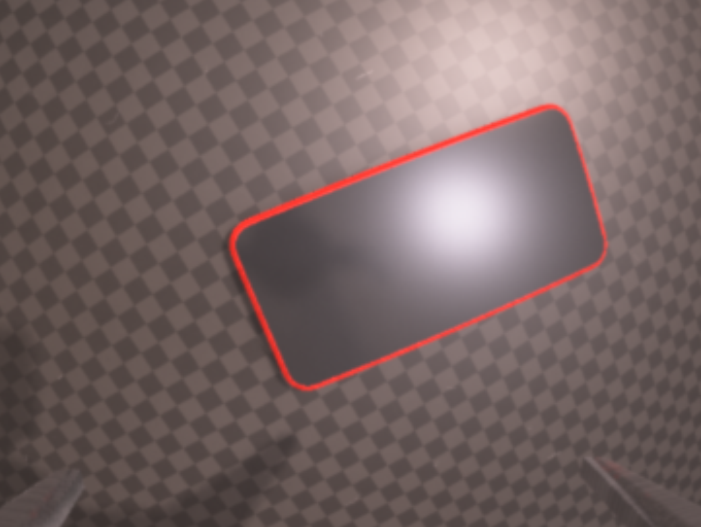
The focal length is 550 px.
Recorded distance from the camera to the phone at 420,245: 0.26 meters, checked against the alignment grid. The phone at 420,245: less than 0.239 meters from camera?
no

